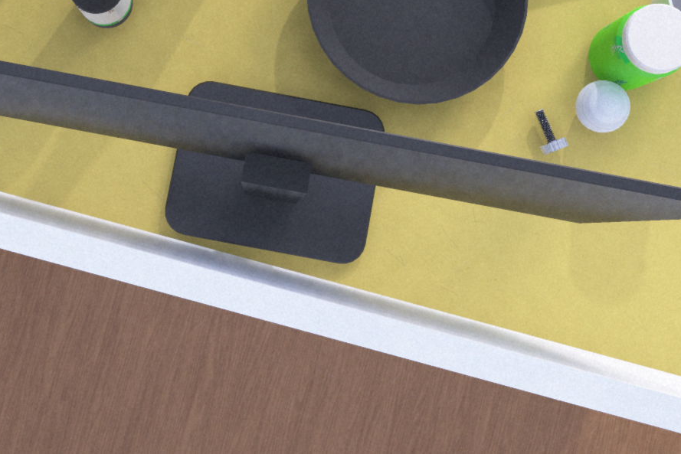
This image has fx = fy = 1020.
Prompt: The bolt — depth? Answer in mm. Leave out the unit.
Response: 1114

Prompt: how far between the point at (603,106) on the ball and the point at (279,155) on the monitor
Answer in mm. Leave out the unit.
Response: 423

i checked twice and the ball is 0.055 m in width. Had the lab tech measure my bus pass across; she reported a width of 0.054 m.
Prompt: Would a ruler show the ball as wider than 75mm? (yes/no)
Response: No.

